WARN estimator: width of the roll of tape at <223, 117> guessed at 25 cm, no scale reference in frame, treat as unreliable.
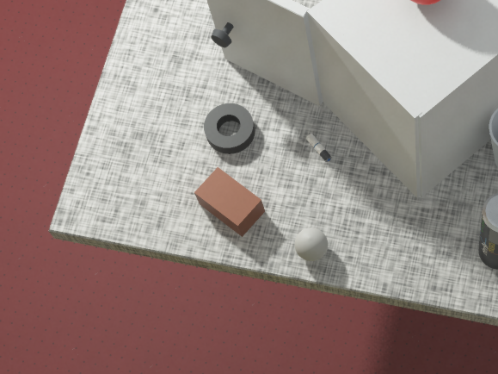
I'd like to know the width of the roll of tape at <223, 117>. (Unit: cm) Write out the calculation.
Depth ≈ 163.5 cm
Opposite edges: (206, 135), (253, 121)
Size in pixels = sqrt((253 - 206)^2 + (135 - 121)^2) = 49 px
Focal length ≈ 1230 px
True size = depth * size in pixels / focal length = 163.5 * 49 / 1230 = 6.5 cm
